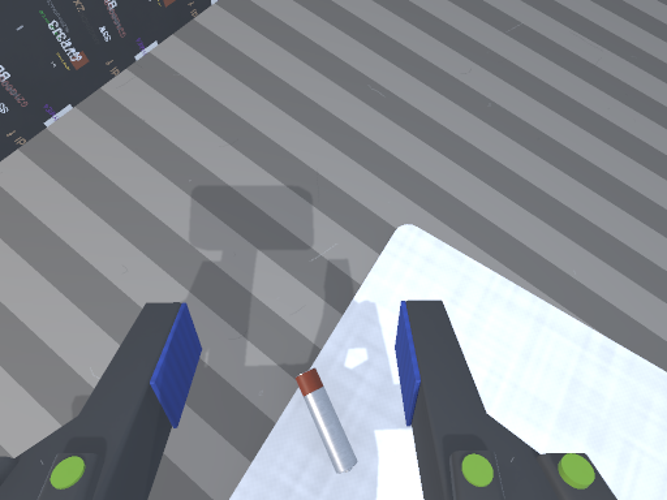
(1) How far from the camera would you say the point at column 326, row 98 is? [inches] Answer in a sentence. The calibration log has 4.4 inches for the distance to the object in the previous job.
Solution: I'd say 9.8 inches.
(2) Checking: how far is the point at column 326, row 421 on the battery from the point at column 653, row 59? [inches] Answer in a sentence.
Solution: It's about 13.2 inches.
